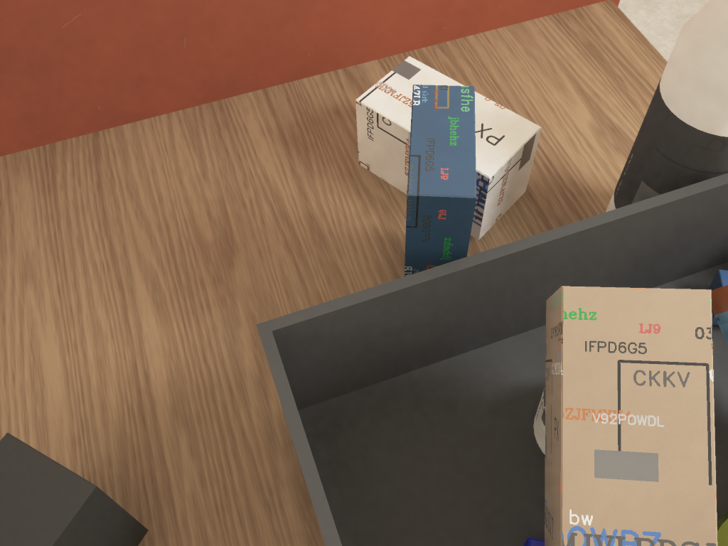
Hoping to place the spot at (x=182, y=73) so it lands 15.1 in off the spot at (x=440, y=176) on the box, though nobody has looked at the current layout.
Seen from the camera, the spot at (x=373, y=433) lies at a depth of 18.9 in.
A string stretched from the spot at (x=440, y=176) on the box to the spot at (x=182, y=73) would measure 13.7 in.
